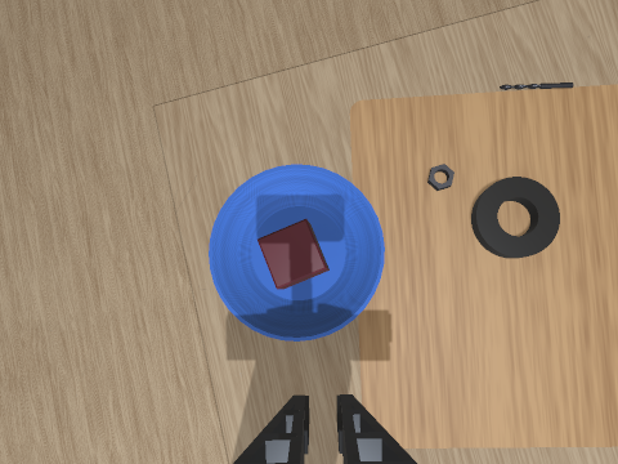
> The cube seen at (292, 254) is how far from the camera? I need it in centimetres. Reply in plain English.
That's 38.6 centimetres.
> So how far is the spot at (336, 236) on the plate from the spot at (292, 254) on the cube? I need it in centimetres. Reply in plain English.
About 5.6 centimetres.
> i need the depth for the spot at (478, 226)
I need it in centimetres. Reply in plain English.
40.1 centimetres, roughly.
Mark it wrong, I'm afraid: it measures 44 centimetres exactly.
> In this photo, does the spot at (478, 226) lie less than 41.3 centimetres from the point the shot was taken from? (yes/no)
no
